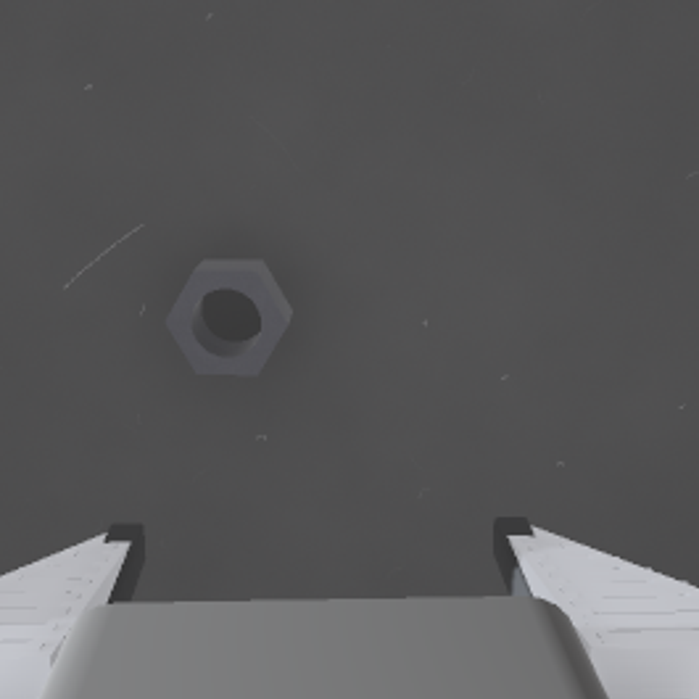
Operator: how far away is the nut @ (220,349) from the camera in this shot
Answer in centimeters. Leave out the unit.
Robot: 22.3
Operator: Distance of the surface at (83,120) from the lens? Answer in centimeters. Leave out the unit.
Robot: 21.6
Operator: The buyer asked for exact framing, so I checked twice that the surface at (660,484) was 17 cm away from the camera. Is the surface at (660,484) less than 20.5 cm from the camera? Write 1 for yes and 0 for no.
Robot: 1
